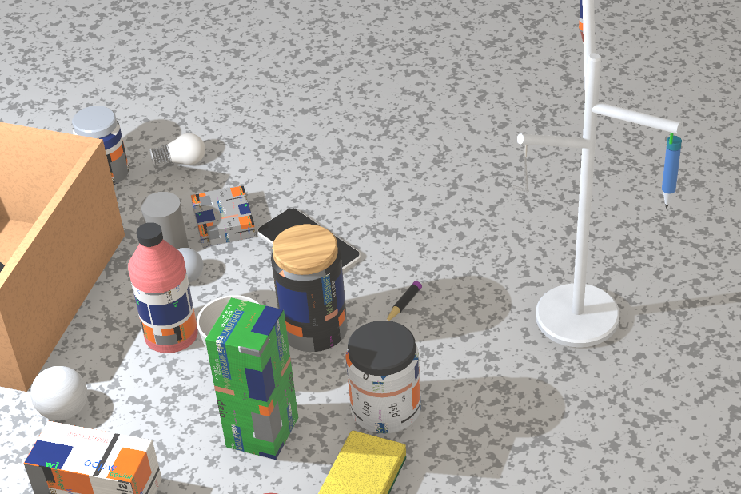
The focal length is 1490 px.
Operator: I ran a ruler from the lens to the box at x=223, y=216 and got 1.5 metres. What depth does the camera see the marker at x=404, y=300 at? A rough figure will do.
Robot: 1.4 metres.
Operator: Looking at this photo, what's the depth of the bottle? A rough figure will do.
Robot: 1.3 metres.
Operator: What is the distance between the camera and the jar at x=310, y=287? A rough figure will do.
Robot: 1.3 metres.
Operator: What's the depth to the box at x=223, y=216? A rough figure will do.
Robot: 1.5 metres.
